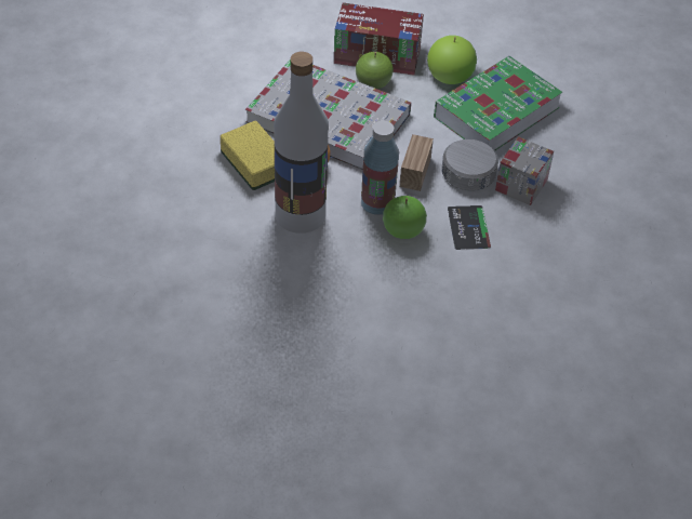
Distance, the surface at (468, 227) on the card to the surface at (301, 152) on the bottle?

Approximately 30 cm.

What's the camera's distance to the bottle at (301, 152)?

172 cm.

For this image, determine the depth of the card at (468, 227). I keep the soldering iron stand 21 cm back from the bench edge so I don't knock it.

I'd say 186 cm.

